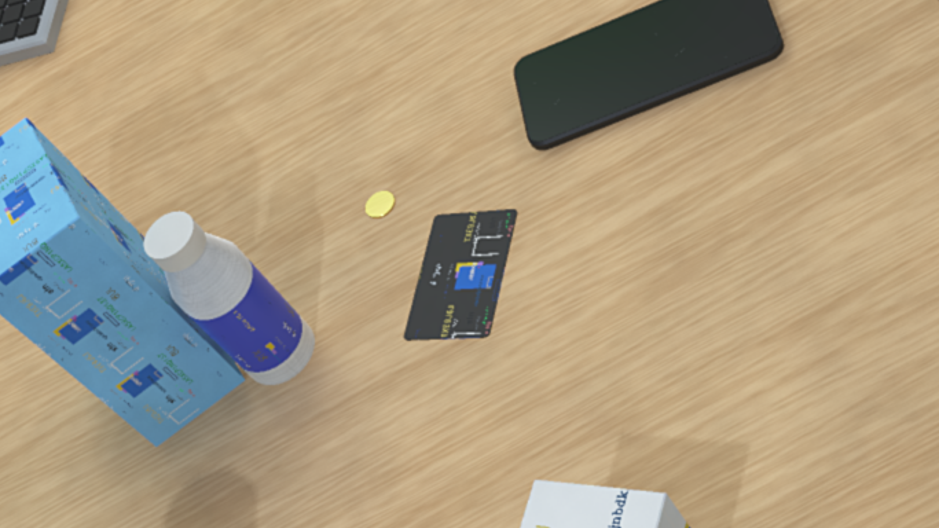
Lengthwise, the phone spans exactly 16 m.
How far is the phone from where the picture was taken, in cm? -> 94.3 centimeters.
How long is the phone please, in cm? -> I think there's been a mix-up: it looks like 15.5 centimeters, not 16 m.
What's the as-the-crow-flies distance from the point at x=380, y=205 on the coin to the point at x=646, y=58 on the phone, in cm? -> 18.1 centimeters.
